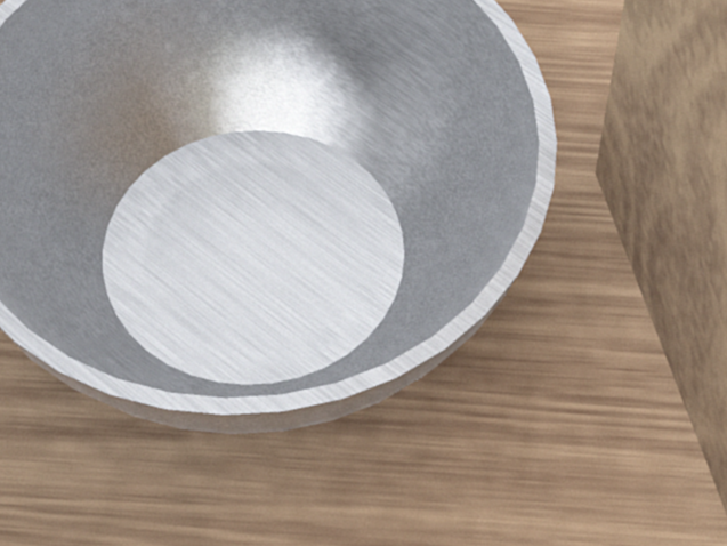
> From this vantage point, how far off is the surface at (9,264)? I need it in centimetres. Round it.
35 centimeters
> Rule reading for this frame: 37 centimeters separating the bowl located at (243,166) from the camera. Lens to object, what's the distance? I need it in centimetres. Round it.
37 centimeters
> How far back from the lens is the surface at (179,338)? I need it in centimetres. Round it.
35 centimeters
